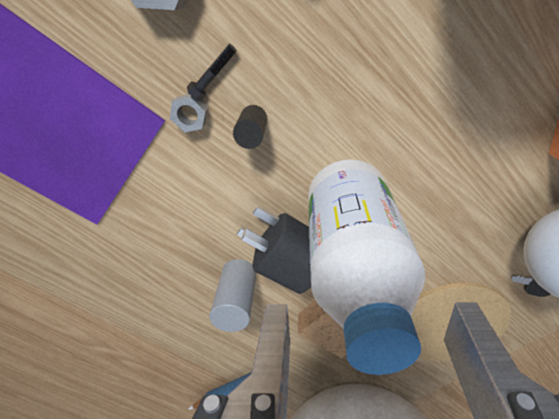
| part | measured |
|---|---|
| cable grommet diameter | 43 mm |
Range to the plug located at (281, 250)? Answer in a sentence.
That's 222 mm.
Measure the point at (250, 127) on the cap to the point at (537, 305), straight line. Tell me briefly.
About 299 mm, straight-line.
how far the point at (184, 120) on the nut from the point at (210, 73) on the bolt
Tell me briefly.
Somewhere around 34 mm.
